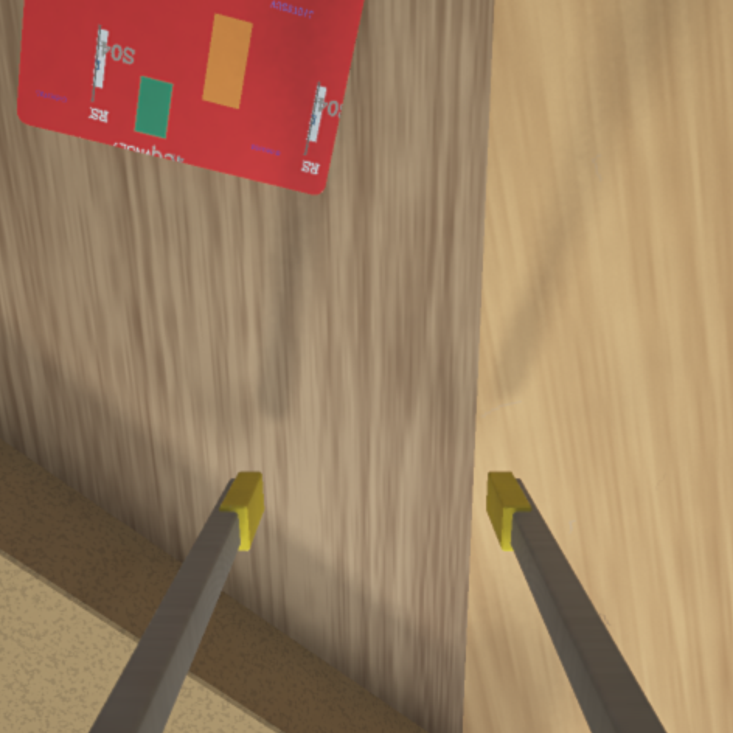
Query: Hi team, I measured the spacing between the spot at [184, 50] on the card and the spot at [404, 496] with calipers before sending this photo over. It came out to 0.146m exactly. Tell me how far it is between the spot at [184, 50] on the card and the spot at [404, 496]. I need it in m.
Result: 0.146
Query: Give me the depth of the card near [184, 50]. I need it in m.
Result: 0.132
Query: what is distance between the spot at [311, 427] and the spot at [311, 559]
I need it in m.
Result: 0.048
